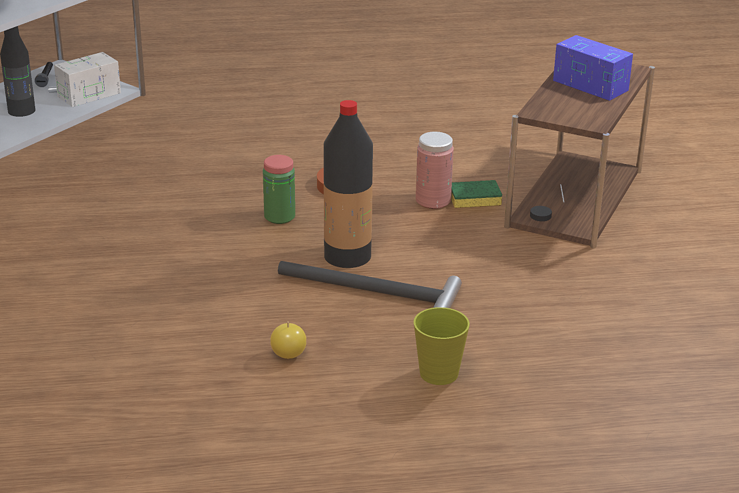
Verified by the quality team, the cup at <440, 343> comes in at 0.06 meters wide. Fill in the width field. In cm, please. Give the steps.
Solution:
Real size = 6.0 cm (given)
Answer: 6.0 cm
